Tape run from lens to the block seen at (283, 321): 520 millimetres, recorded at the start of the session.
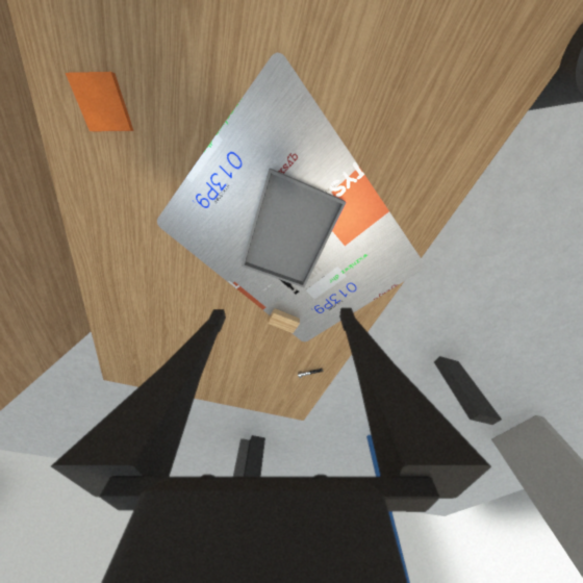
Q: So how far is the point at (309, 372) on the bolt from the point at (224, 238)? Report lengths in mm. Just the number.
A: 442
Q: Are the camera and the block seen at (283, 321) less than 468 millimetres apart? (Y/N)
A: N
